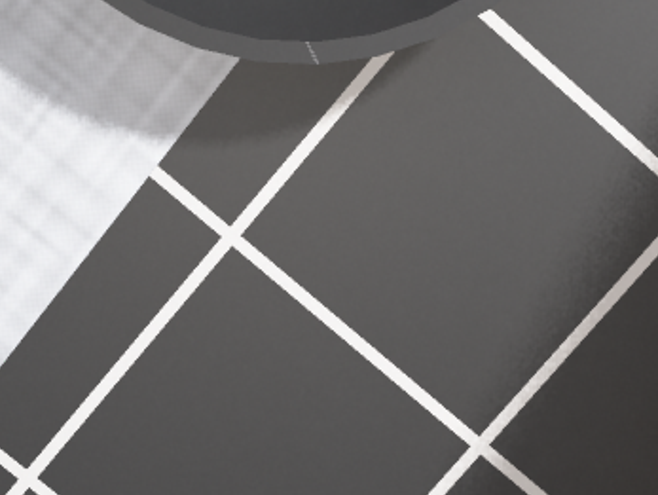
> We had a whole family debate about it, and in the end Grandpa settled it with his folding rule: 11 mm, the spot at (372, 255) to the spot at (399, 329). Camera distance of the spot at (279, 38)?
136 mm.
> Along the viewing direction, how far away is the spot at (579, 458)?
157 mm.
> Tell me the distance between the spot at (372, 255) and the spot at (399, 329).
11 mm.
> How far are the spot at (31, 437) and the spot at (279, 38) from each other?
69 mm.
